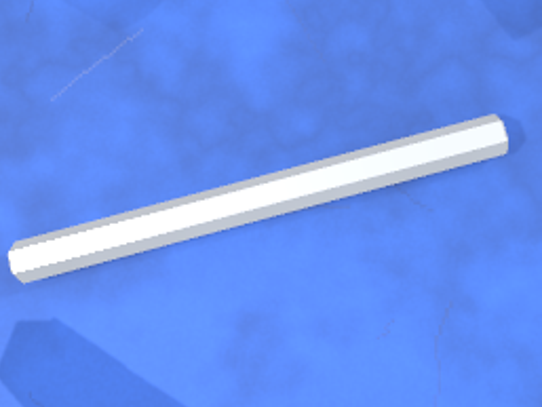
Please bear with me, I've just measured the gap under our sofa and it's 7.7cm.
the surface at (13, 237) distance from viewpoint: 12.4cm
